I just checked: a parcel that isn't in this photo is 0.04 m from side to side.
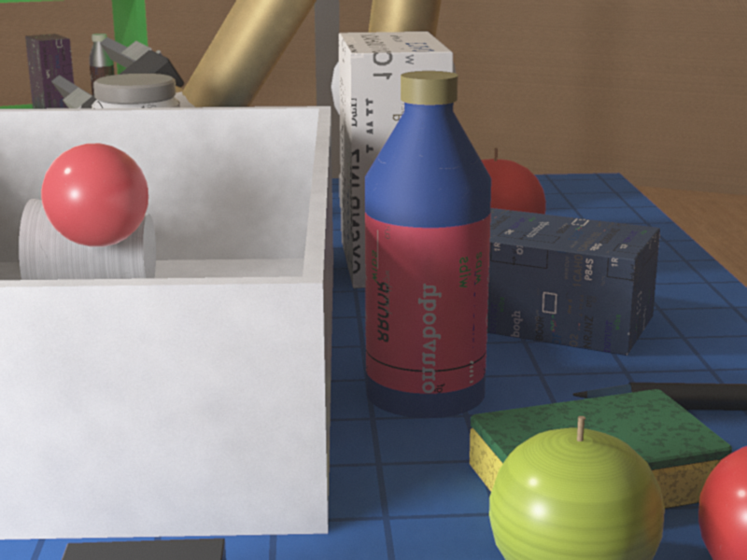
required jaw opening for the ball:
0.065 m
